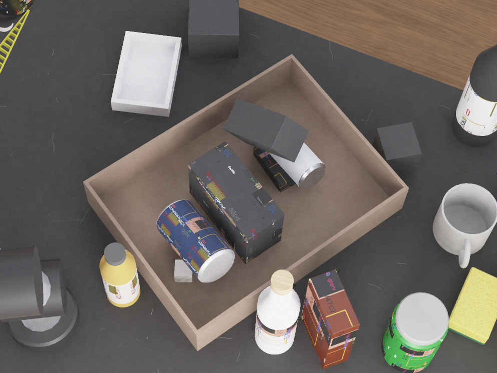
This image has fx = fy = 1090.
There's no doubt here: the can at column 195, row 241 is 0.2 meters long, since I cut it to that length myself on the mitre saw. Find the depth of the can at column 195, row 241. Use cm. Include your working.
True size ≈ 20.0 cm (from the question)
Endpoints: (167, 206), (223, 274)
Size in pixels = √((223 − 167)² + (274 − 206)²) = 88 px
Depth = focal length × true size / size in pixels = 1090 × 20.0 / 88 = 247.7 cm
